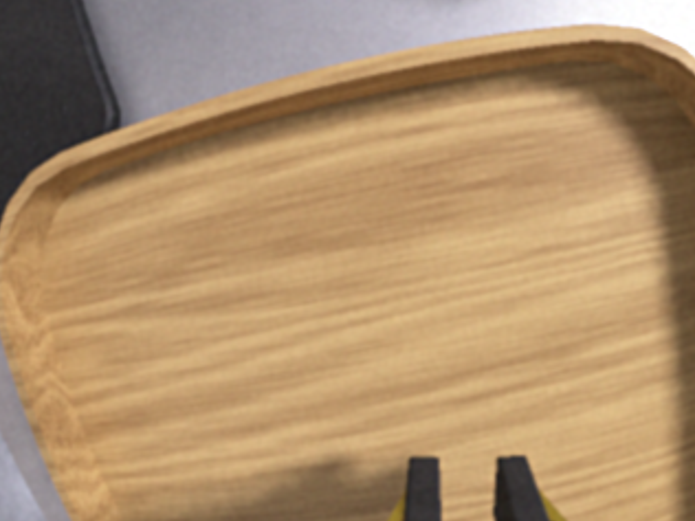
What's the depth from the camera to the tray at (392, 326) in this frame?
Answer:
Looks like 5.7 inches.
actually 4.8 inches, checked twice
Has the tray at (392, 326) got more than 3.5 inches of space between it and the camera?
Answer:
yes
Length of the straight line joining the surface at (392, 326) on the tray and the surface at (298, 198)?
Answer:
It comes to 1.5 inches.
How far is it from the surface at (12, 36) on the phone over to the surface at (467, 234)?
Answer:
It comes to 5.7 inches.
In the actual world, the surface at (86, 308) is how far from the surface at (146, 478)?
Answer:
I get 2.1 inches.
